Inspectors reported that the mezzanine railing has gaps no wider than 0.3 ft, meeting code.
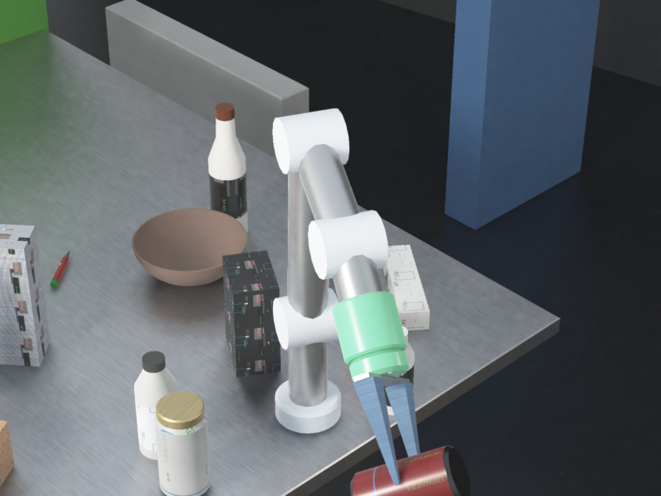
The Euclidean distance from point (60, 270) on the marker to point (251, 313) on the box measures 1.4 ft.
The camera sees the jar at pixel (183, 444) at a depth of 6.1 ft.
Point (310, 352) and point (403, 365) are 1 ft apart.
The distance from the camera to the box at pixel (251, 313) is 6.8 ft.
